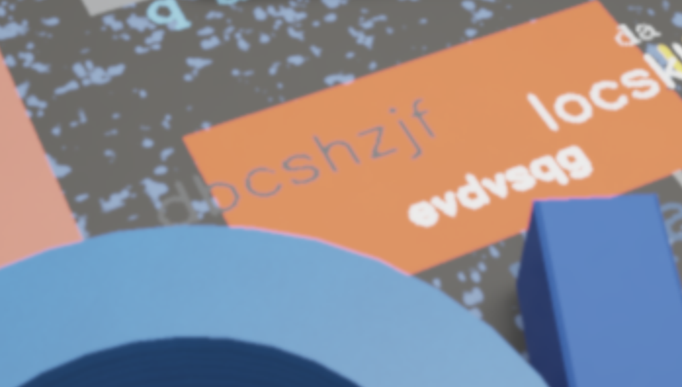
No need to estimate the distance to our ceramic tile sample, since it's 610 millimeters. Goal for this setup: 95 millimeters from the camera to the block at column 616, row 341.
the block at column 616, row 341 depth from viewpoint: 199 millimeters.
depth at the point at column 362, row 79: 276 millimeters.
